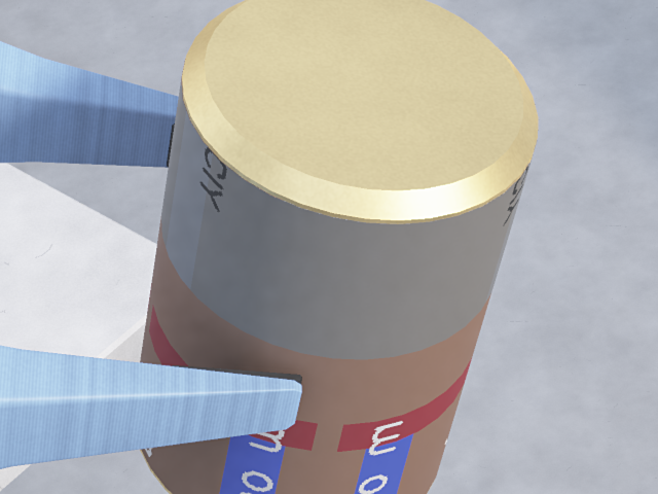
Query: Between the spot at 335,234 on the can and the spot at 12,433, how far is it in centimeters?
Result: 7.6 cm
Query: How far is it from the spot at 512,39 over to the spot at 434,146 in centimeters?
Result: Estimated: 205.4 cm.
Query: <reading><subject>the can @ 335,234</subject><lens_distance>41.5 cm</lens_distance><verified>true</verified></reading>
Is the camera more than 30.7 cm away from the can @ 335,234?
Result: Yes.
